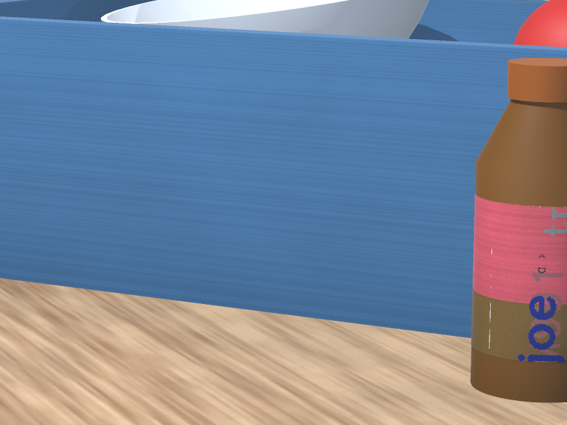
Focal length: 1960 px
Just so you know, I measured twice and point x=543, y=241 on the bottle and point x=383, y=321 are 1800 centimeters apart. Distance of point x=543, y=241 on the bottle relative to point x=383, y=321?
I think there's been a mix-up: it looks like 14 centimeters, not 1800 centimeters.

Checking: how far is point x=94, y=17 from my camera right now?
About 106 centimeters.

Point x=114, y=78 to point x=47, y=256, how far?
About 9 centimeters.

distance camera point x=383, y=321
About 82 centimeters.

